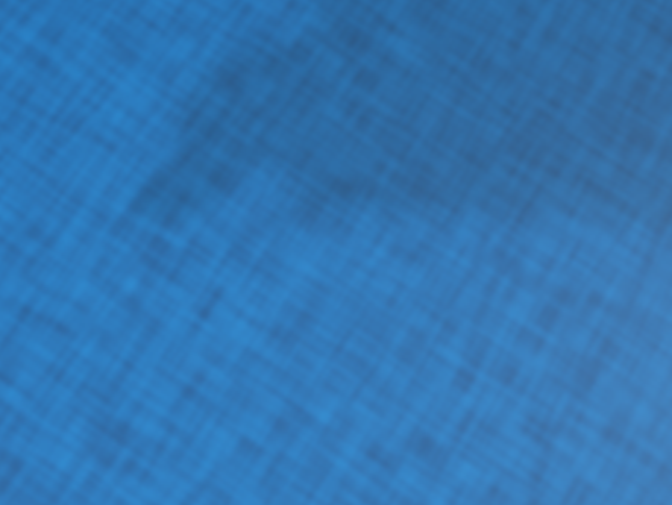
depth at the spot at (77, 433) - 37 cm.
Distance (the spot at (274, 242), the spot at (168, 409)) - 7.1 cm.
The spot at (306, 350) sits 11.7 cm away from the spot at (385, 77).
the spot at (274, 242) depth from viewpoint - 43.6 cm.
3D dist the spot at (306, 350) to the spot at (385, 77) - 11.7 cm.
